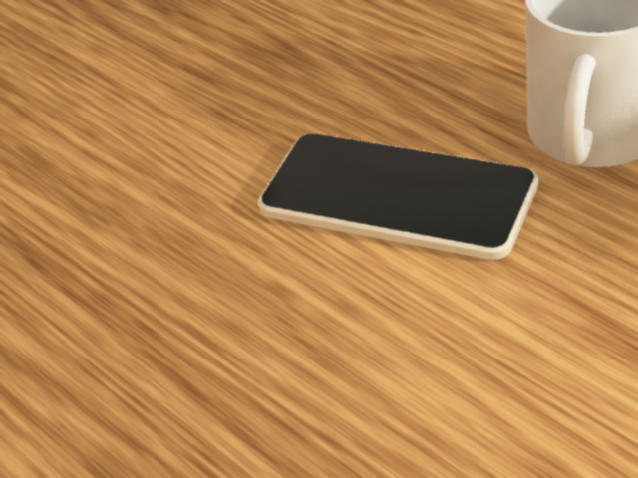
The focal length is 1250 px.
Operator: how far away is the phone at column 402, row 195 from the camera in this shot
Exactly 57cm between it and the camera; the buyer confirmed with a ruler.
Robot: 57cm
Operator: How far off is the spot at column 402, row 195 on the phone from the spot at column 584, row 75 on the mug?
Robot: about 9.9cm
